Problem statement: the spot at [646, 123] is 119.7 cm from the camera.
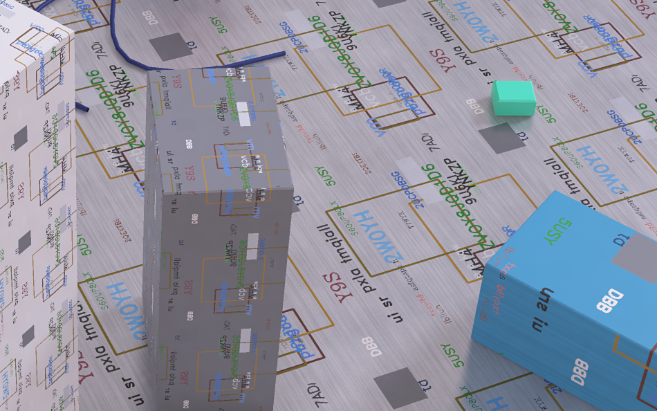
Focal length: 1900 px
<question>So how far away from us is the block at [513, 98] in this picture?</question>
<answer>That's 118.3 cm.</answer>
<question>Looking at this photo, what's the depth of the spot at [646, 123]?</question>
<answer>The answer is 119.7 cm.</answer>
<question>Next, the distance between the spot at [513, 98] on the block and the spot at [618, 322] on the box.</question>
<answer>It comes to 23.8 cm.</answer>
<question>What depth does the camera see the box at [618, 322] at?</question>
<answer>The depth is 98.5 cm.</answer>
